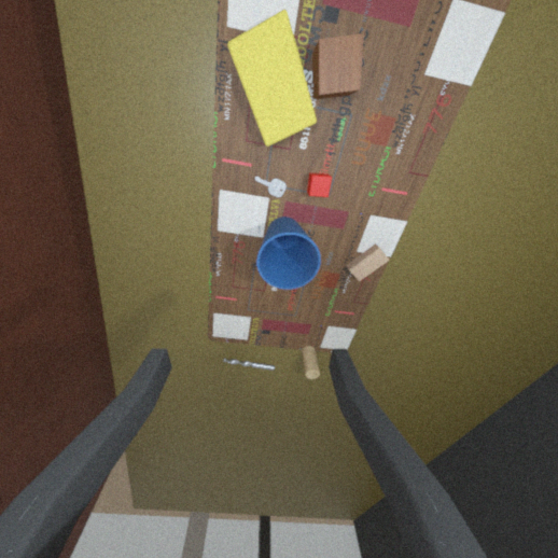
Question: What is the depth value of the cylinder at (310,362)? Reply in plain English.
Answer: The camera depth at the cylinder at (310,362) is 21.1in.

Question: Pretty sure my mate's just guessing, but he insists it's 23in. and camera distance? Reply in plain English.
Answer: The camera is separated from the cylinder at (310,362) by 21.1in.

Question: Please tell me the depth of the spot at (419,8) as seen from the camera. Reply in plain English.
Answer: The camera sees the spot at (419,8) at a depth of 11.2in.

